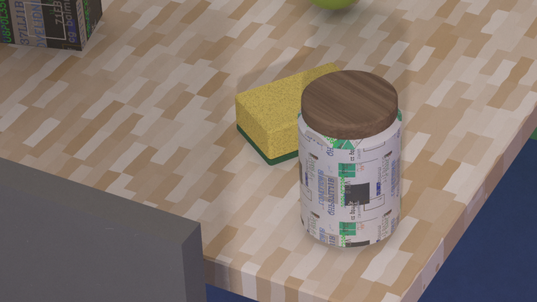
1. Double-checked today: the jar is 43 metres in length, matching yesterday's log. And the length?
About 0.14 metres, going by the photo. Is 43 metres a typo?
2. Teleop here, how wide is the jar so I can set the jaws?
Approx. 0.08 metres.
